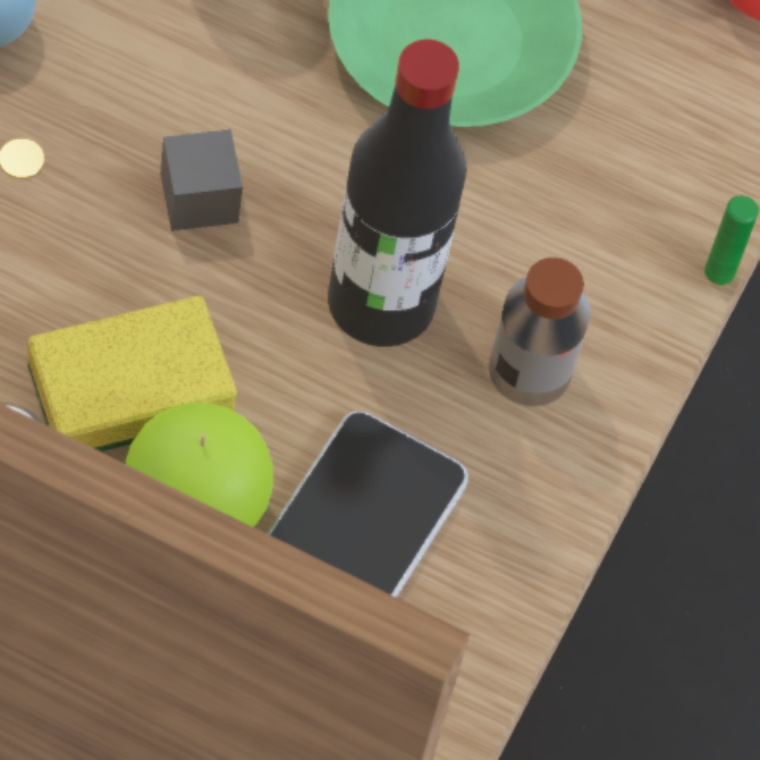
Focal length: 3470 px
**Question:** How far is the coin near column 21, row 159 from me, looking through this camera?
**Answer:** 1.94m.

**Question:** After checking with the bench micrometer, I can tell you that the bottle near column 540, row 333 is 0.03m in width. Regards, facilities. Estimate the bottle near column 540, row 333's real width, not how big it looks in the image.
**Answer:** 0.03m wide.

